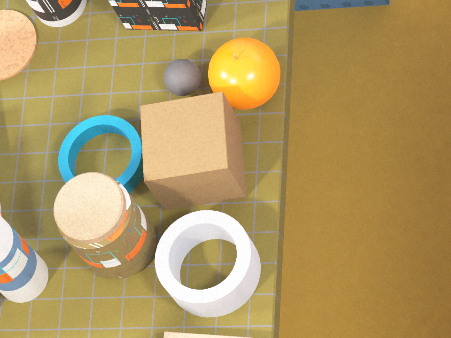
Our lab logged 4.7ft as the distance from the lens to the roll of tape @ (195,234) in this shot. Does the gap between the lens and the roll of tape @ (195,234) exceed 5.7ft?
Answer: Nope.
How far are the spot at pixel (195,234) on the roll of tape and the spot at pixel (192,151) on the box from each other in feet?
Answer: About 0.2ft.
